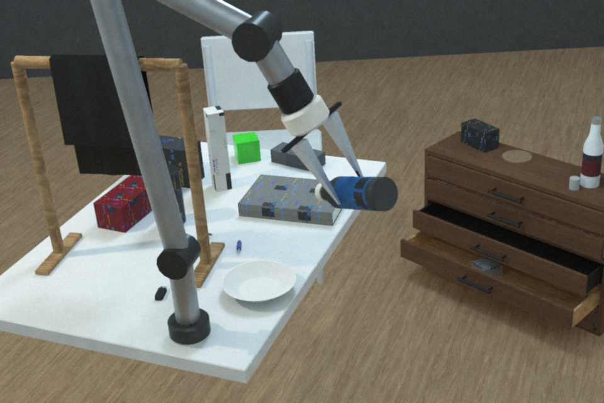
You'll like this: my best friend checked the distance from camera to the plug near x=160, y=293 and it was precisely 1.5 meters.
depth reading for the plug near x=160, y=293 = 1.5 meters
